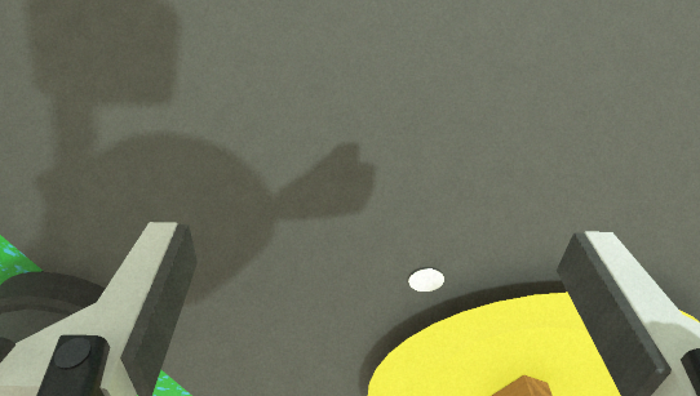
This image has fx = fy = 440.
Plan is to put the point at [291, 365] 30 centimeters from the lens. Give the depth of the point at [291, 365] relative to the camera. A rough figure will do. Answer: 33 centimeters from the camera.
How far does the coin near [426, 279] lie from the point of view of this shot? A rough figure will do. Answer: I'd say 26 centimeters.
